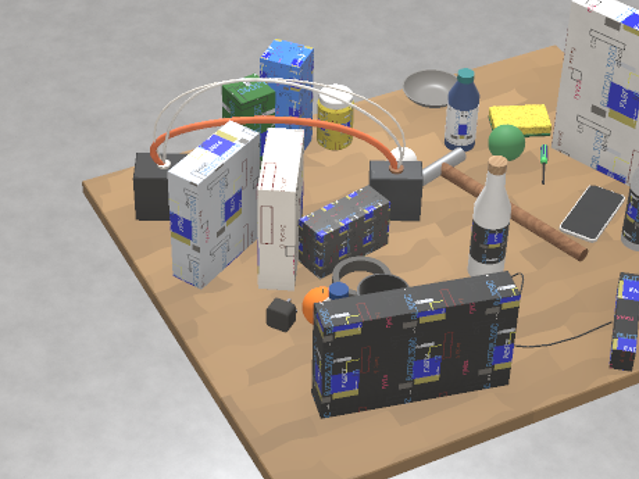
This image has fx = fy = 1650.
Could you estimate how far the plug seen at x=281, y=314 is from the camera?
approximately 2.61 metres
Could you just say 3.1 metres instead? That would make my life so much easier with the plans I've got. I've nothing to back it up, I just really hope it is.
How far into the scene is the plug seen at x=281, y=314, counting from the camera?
approximately 2.61 metres
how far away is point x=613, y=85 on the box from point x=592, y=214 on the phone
approximately 0.22 metres
